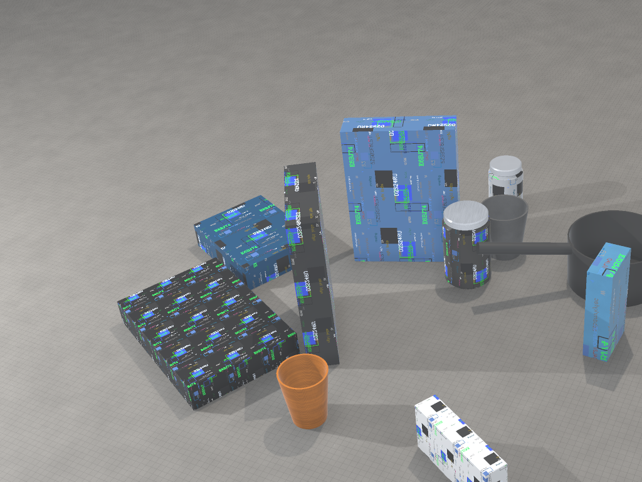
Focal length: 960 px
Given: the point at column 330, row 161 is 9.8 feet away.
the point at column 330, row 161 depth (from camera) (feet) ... 9.8
